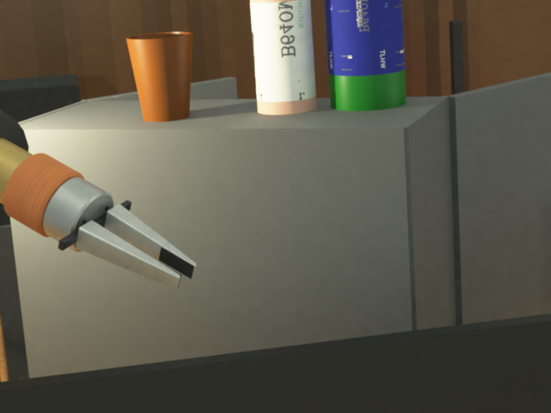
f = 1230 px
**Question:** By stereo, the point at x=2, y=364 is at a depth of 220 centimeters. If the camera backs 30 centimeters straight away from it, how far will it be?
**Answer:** 250 centimeters

